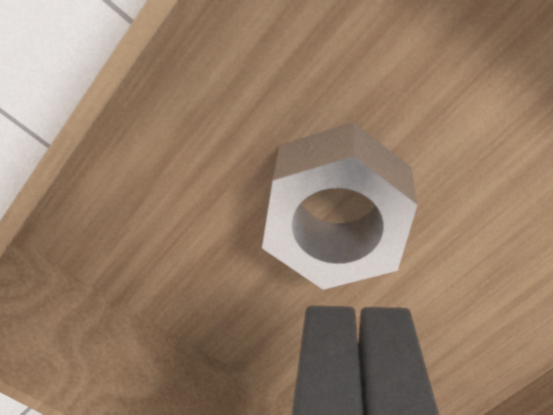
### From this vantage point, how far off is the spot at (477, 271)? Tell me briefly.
I'd say 0.178 meters.

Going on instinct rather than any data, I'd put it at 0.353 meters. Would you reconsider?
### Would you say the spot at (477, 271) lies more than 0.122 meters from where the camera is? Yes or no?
yes

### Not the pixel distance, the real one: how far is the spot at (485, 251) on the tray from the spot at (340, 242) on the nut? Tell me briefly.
I'd say 0.039 meters.

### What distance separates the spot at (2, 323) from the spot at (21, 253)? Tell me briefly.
It's about 0.024 meters.

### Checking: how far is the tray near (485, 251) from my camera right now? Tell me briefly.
Around 0.174 meters.

